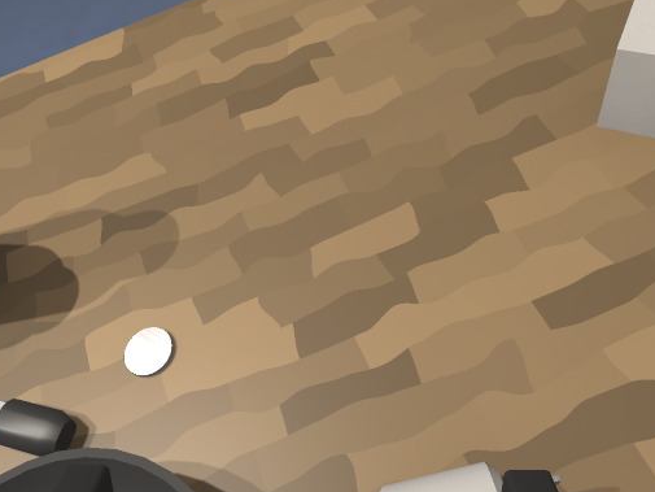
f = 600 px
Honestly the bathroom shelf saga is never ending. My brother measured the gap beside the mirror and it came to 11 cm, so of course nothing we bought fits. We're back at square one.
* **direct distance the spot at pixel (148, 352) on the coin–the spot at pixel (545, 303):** 15 cm.
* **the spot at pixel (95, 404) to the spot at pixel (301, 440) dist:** 8 cm.
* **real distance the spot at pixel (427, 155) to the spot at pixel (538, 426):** 12 cm.
